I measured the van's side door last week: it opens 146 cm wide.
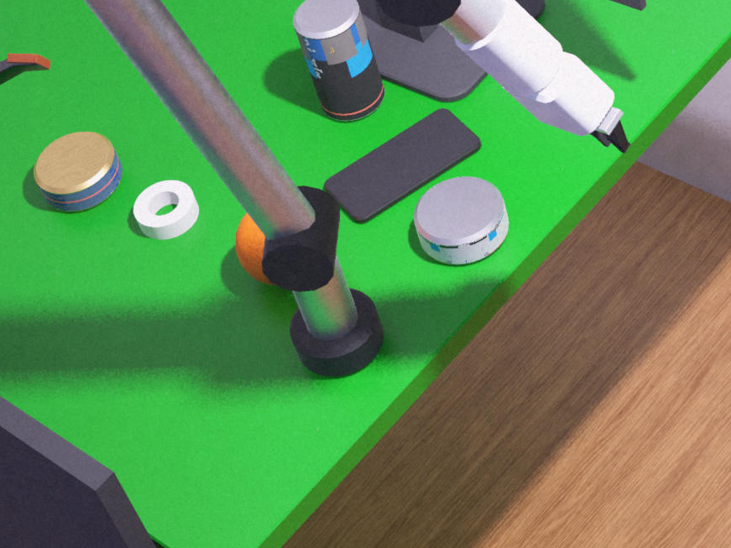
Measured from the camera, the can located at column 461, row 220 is 185 cm away.
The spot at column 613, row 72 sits 198 cm from the camera.
